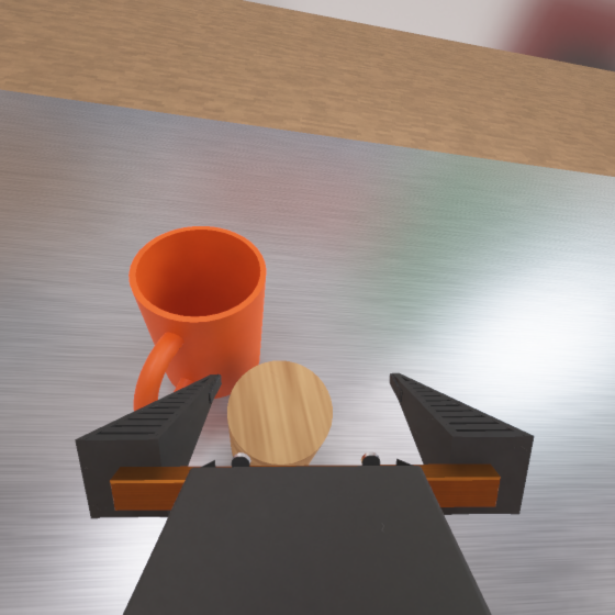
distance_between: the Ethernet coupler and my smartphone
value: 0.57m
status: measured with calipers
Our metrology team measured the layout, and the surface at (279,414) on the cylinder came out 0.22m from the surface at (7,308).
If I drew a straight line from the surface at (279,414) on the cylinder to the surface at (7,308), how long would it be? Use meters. 0.22m
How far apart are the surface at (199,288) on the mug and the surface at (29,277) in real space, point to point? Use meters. roughly 0.15m
